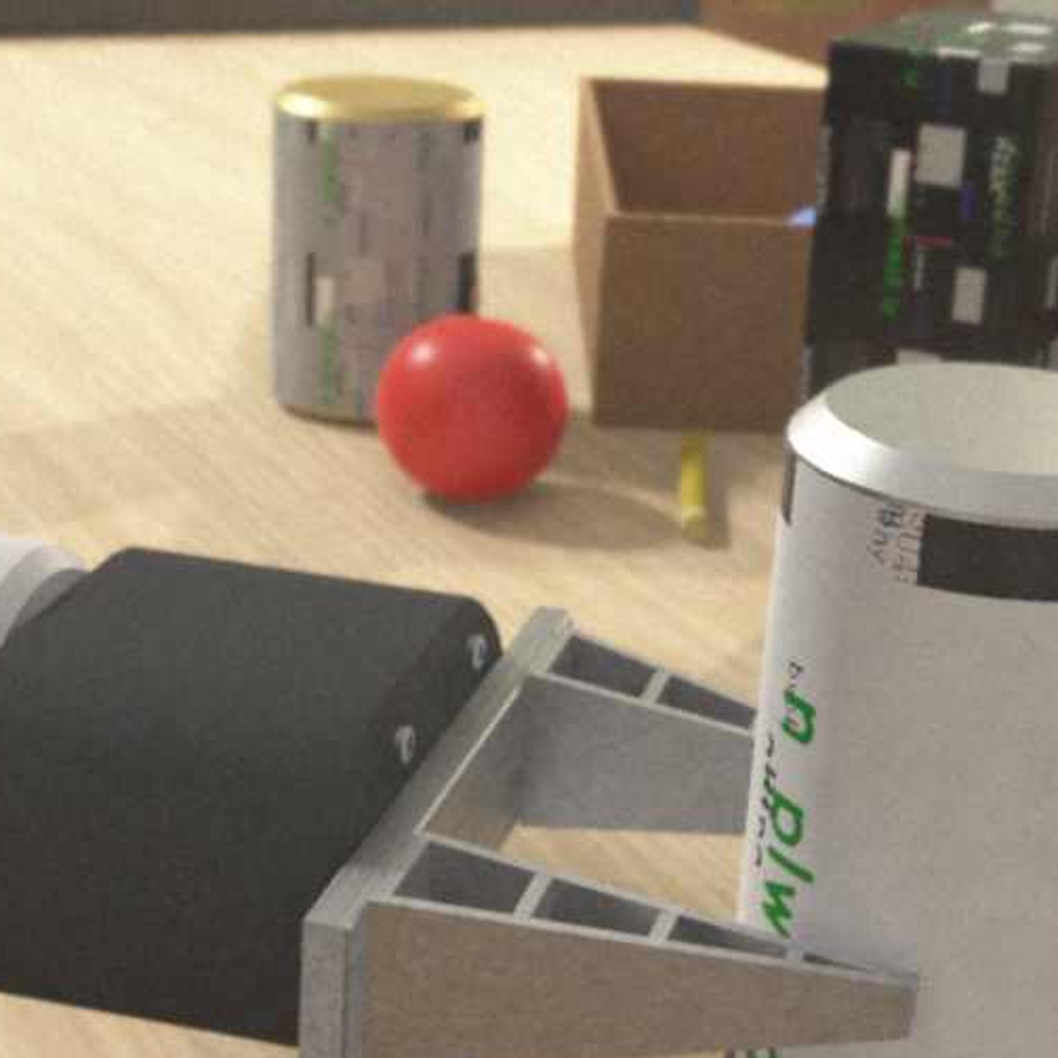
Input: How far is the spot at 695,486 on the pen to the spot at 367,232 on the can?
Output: About 14.9 centimetres
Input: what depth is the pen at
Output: About 88.4 centimetres
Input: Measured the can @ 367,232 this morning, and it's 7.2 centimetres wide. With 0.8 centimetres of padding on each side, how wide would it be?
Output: 8.8 centimetres
